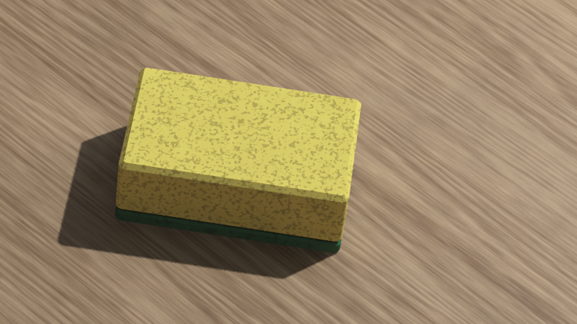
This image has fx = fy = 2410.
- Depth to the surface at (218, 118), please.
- approx. 39.9 in
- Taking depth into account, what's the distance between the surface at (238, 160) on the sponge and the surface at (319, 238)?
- approx. 1.9 in
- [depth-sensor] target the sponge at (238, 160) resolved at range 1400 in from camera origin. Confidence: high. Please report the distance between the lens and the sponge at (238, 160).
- Roughly 39.2 in. The 1400 in figure must have the wrong number or unit.
